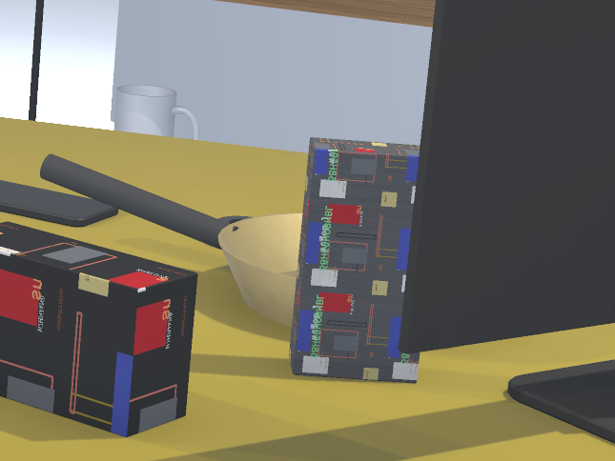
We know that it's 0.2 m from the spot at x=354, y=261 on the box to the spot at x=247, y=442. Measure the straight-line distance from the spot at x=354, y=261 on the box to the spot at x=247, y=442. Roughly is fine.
0.2 m
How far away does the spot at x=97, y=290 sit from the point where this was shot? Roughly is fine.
1.6 m
